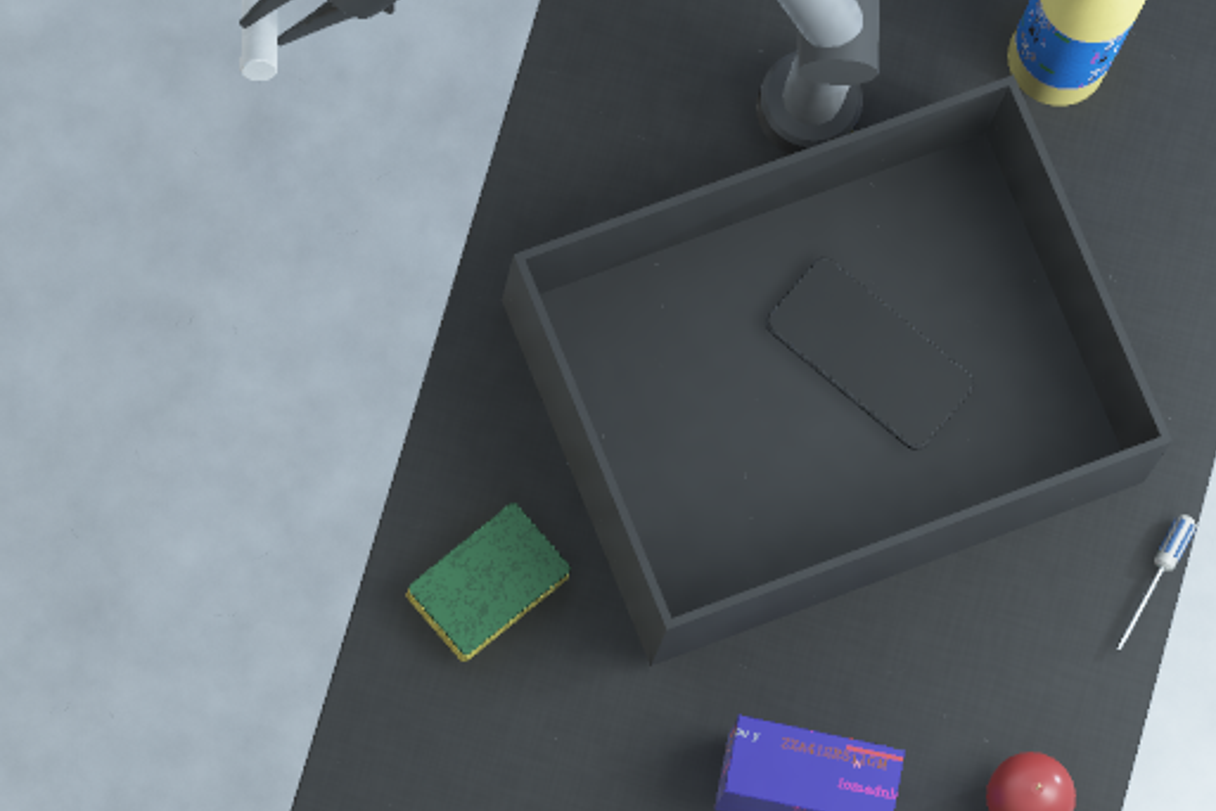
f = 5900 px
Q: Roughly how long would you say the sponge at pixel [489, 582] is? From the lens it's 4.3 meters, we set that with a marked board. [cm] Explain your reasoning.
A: Distance ≈ 430.0 cm (given)
Endpoints: (432, 627), (544, 536)
Size in pixels = √((544 - 432)² + (627 - 536)²) = 144 px
True size = distance · size in pixels / focal length = 430.0 · 144 / 5900 = 10.5 cm
